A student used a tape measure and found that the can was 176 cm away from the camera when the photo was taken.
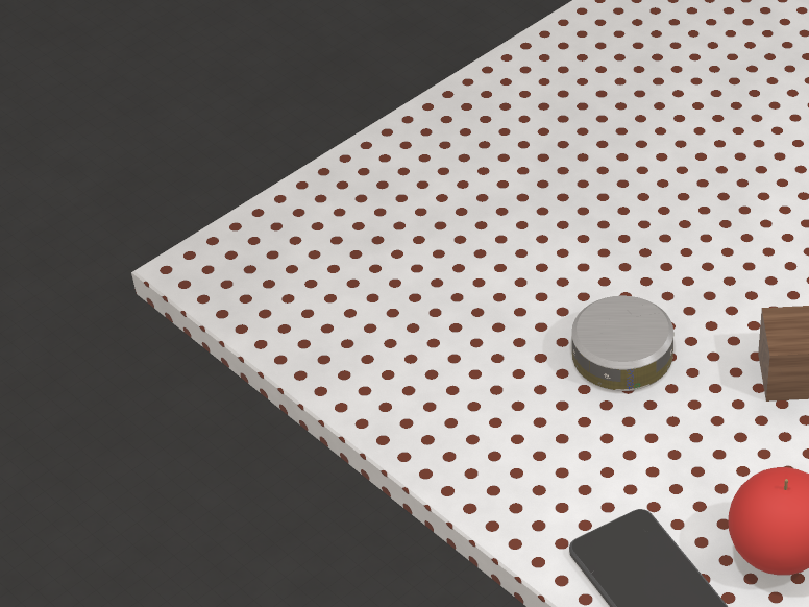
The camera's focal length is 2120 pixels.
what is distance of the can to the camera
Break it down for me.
Depth = 176.0 cm, as given
So the depth is 176.0 cm.
